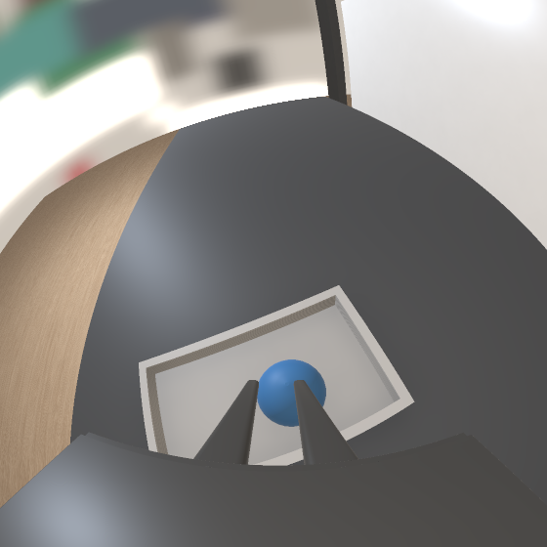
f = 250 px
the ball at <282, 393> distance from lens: 12.4 centimetres.
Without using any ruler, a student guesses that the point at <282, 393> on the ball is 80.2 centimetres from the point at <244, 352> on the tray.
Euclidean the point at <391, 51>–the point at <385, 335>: 79.1 centimetres.
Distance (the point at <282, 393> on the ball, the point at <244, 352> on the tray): 7.1 centimetres.
